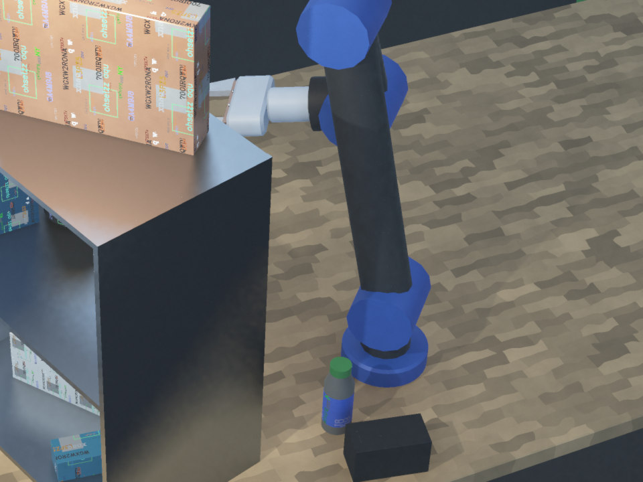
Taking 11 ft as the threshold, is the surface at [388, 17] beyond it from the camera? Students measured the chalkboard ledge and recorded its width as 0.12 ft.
yes
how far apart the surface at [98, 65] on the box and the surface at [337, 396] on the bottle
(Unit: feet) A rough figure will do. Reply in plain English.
Around 2 ft.
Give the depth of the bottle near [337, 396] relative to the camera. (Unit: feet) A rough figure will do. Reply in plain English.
8 ft from the camera.
